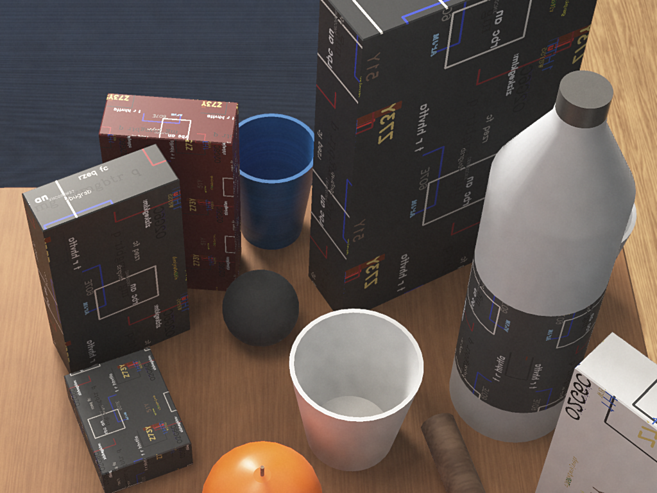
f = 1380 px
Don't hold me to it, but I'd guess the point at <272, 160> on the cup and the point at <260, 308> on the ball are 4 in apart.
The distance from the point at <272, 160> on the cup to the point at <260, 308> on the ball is 6 in.
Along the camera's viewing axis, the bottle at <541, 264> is 32 in out.
